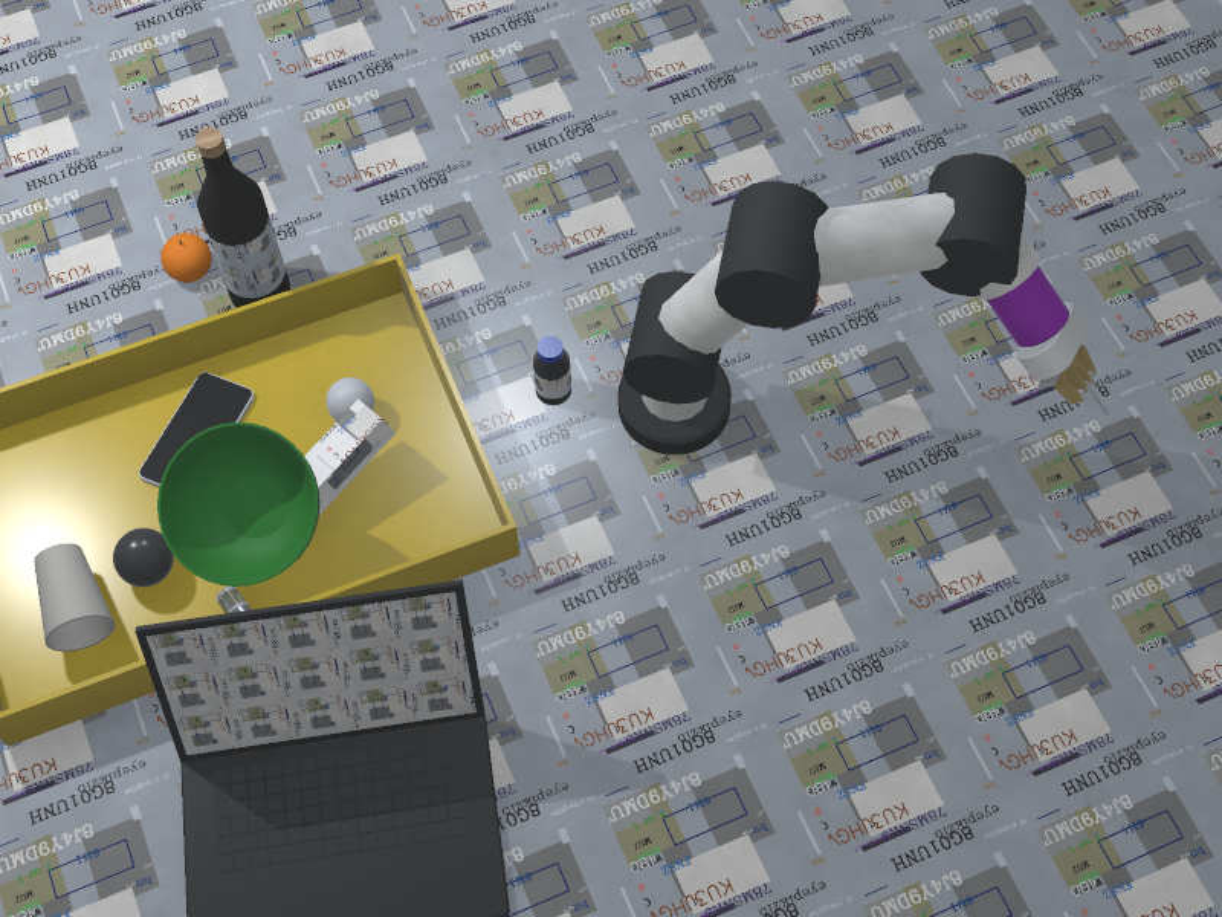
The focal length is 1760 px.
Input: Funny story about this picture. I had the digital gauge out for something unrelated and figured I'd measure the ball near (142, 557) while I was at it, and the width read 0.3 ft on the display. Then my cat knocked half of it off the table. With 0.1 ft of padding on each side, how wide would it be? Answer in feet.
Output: 0.5
